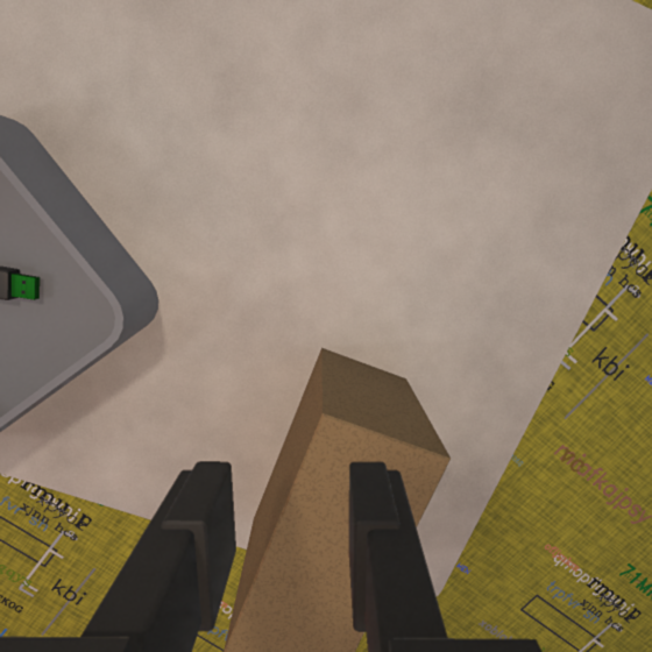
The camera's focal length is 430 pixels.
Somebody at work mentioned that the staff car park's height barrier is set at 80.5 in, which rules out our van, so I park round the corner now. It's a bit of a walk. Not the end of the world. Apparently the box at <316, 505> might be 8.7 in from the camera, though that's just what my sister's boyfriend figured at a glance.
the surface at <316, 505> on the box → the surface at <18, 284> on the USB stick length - 7.5 in
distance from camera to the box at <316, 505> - 6.6 in
